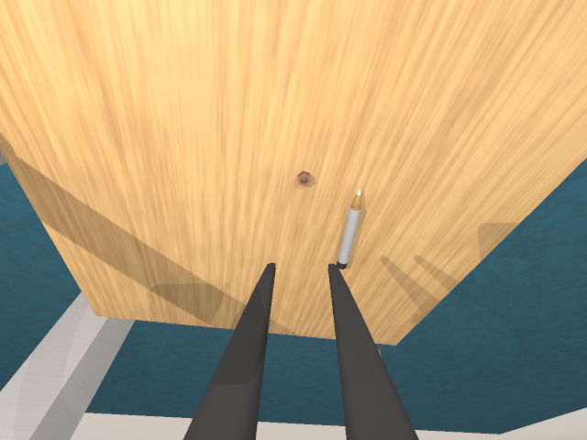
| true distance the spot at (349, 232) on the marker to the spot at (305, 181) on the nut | 8.2 cm |
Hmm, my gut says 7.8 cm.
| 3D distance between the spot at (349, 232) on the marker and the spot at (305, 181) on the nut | 8.2 cm |
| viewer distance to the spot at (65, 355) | 118.5 cm |
